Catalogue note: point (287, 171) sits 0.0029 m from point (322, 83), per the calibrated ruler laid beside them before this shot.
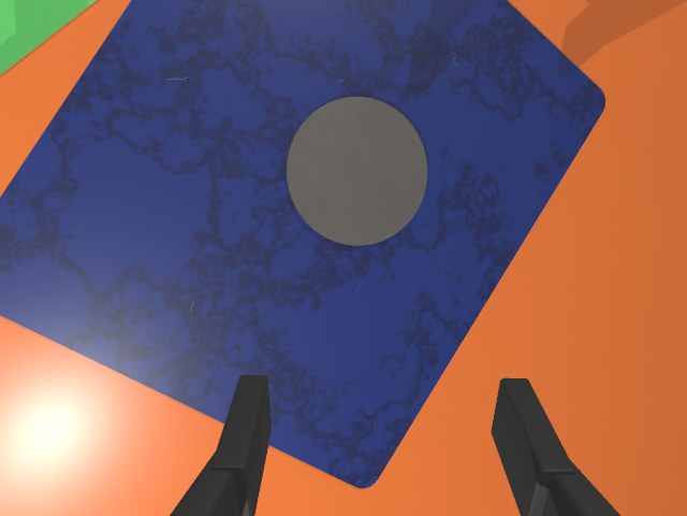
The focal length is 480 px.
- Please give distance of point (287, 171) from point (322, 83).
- 0.0029 m can't be right. It looks like about 0.06 m.
